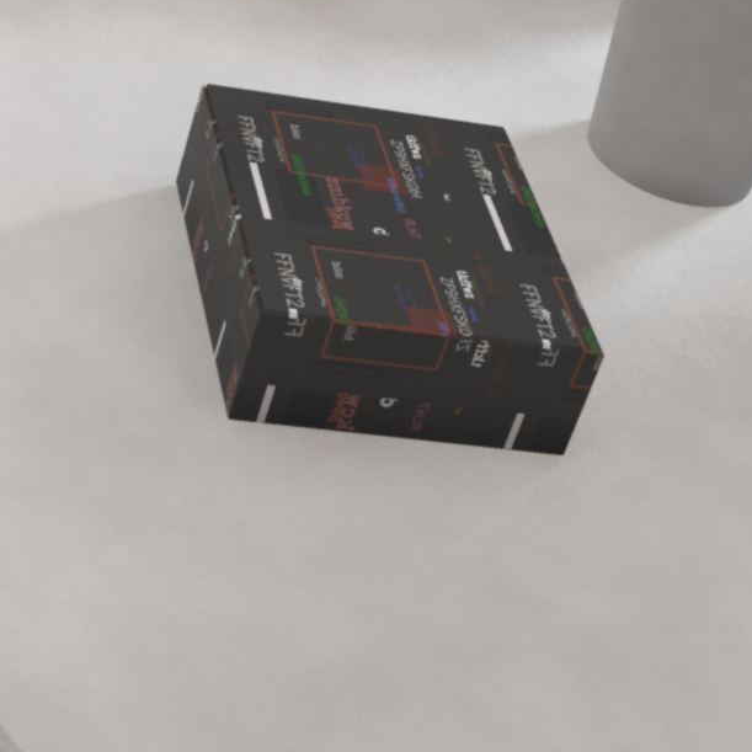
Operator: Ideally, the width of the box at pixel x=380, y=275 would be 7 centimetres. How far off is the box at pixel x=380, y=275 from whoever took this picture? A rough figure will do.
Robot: 50 centimetres.
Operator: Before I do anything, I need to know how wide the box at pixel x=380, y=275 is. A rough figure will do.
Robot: 9 centimetres.
